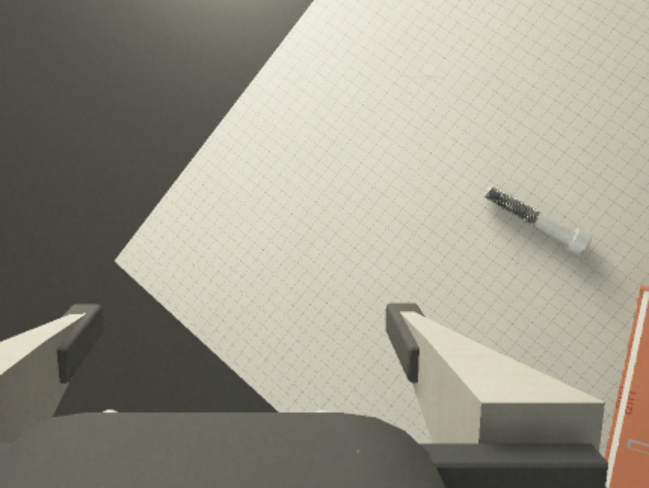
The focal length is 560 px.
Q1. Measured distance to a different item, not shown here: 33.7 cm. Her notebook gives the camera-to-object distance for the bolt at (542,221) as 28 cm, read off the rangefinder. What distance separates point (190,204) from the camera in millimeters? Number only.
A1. 312

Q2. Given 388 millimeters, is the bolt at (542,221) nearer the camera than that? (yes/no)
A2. Yes

